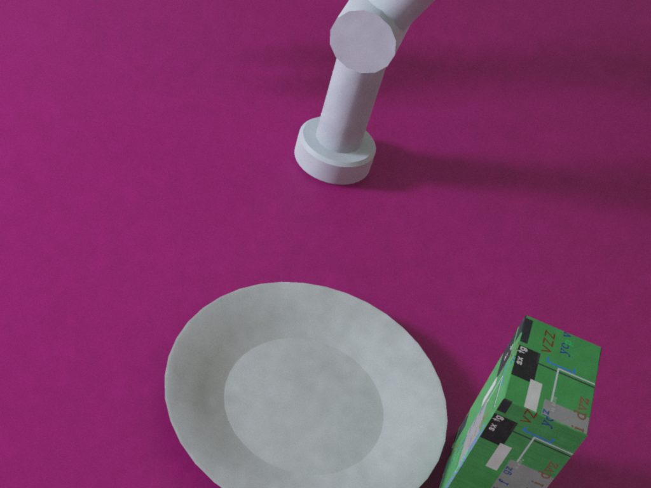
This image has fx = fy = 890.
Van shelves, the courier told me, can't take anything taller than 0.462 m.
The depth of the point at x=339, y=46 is 0.932 m.
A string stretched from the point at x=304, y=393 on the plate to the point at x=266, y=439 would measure 0.064 m.
